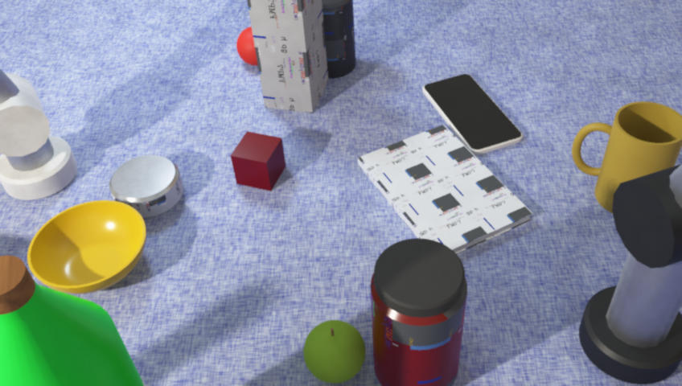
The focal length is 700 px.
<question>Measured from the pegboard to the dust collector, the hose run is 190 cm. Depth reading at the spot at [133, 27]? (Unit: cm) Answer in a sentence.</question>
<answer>Measured from the camera, the spot at [133, 27] is 117.2 cm away.</answer>
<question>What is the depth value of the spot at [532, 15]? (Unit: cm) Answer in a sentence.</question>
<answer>In camera coordinates, the spot at [532, 15] has a depth of 113 cm.</answer>
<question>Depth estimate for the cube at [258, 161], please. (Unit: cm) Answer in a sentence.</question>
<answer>The distance between the lens and the cube at [258, 161] is 84.4 cm.</answer>
